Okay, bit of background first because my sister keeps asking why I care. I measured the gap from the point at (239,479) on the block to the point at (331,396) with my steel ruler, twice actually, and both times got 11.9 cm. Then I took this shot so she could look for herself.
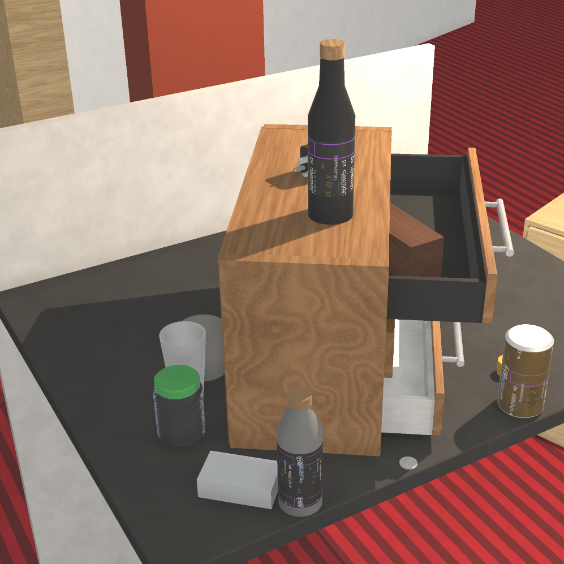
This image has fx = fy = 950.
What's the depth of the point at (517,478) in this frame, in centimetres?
183 cm

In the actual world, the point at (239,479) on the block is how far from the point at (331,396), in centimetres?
11.9 cm

